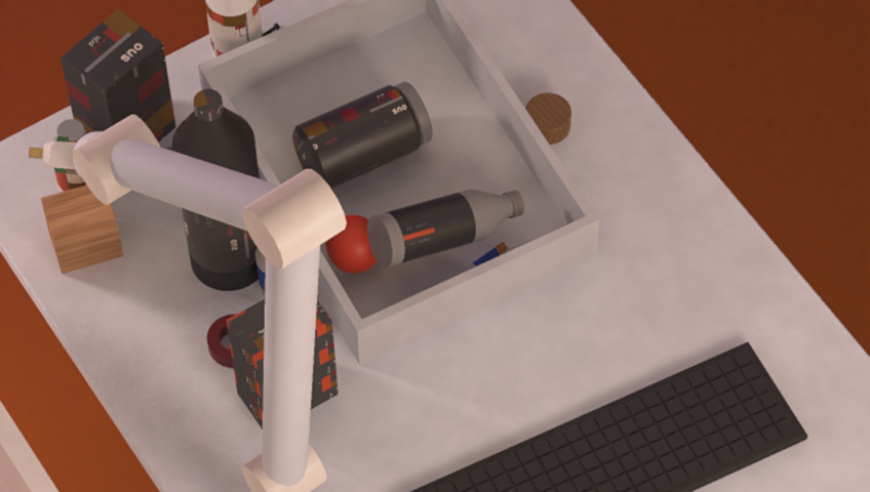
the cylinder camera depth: 3.19 m
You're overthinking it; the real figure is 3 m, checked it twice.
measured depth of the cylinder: 3 m
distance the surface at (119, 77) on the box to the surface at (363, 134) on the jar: 0.26 m
